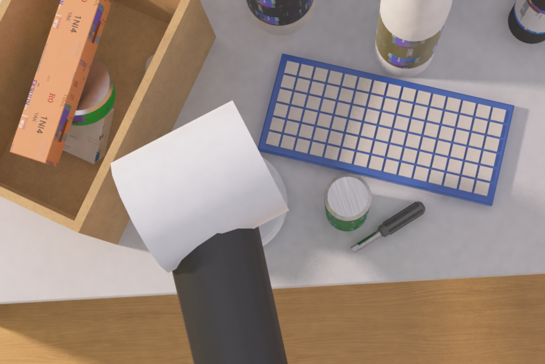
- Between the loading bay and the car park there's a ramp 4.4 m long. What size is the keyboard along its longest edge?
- 0.3 m
